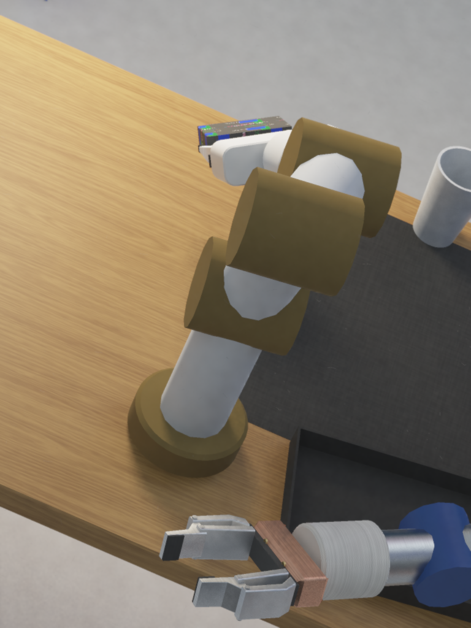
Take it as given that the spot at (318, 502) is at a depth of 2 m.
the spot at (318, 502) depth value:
2 m
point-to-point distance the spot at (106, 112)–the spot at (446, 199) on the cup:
0.4 m
